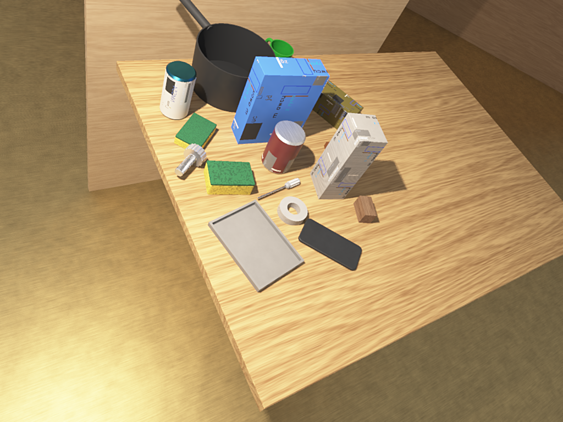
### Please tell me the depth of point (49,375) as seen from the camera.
1.414 m.

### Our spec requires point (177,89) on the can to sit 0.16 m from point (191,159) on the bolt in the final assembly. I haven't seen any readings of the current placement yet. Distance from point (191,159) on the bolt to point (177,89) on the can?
0.156 m.

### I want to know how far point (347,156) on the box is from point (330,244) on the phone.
0.197 m.

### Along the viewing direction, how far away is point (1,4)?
2.243 m.

